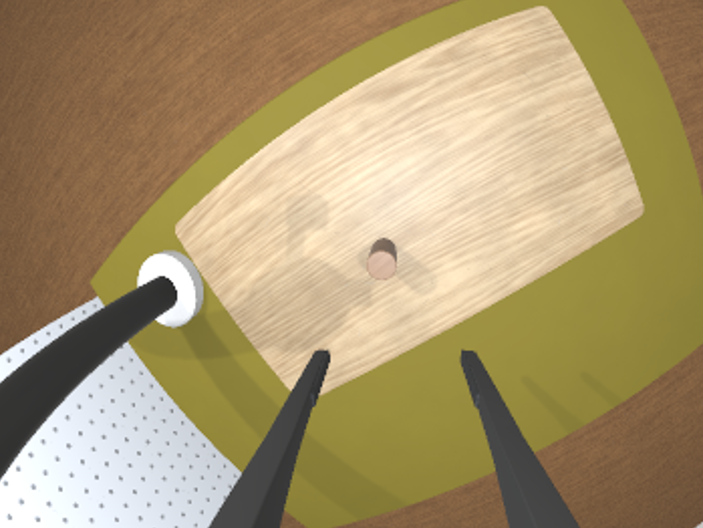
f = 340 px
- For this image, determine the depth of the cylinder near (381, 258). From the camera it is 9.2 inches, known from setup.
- Depth: 9.2 inches.
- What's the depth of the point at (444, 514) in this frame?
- That's 50 inches.
